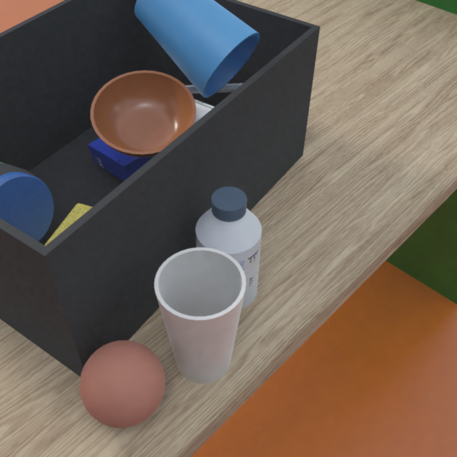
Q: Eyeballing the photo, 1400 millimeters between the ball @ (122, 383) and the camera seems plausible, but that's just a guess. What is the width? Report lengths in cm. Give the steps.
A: Depth: about 44.4 cm
Edge pixels: (80, 384), (165, 384)
Size in pixels = 165 - 80 = 85 px
Focal length: about 570 px
True size = depth * size in pixels / focal length = 44.4 * 85 / 570 = 6.6 cm
